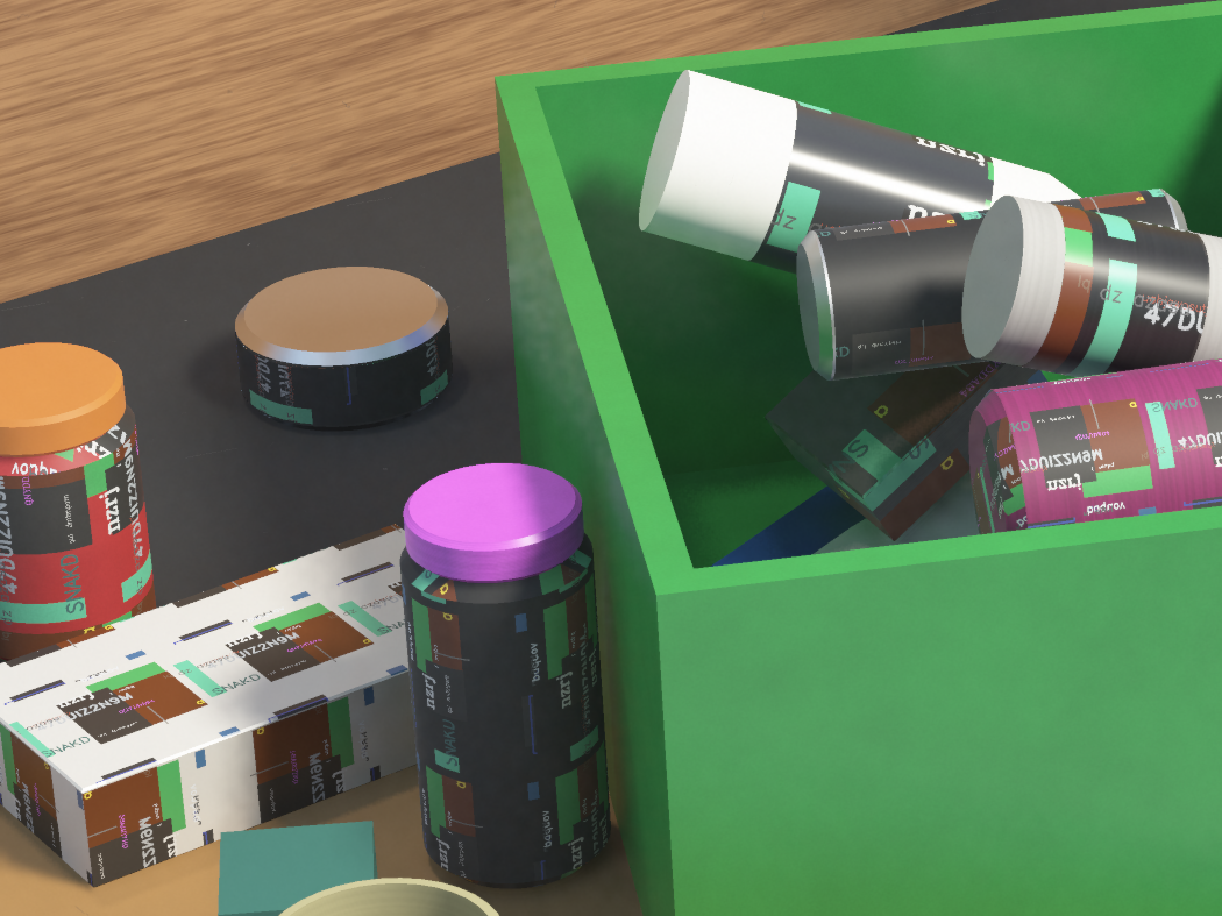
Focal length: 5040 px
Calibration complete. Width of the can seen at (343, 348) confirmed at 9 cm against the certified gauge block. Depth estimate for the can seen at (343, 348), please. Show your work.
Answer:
Real size = 9.0 cm (as stated)
Edges: (238, 357), (449, 340)
Size in the image = √((449 - 238)² + (357 - 340)²) = 212 px
Distance = focal length × real size / size in the image = 5040 × 9.0 / 212 = 214.0 cm
